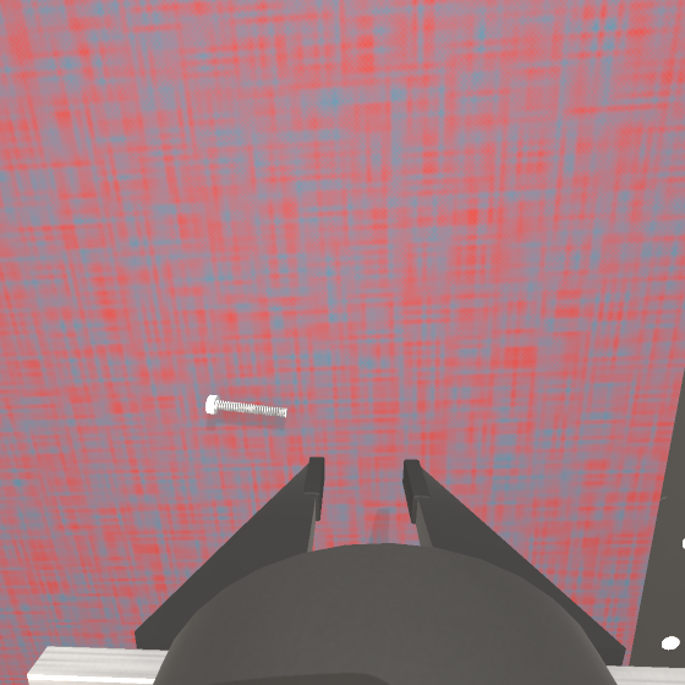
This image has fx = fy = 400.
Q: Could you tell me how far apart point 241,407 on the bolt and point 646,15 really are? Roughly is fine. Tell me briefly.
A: Straight line: 19 centimeters.
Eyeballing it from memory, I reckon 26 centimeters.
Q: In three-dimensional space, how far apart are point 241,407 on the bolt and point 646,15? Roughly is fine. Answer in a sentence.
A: They're about 19 centimeters apart.
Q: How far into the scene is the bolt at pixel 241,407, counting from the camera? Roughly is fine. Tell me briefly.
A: Around 16 centimeters.
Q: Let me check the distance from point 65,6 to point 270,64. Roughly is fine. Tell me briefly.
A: Roughly 7 centimeters.
